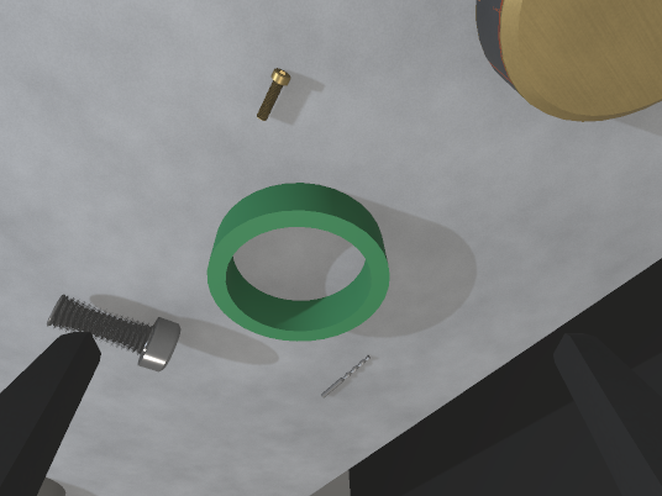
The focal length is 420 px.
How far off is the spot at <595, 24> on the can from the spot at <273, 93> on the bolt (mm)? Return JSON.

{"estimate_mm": 115}

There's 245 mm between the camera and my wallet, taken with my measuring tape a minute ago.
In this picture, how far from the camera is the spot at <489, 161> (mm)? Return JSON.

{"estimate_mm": 205}

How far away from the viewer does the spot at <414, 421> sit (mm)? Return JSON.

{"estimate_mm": 364}

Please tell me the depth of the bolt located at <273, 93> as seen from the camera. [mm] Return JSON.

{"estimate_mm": 174}

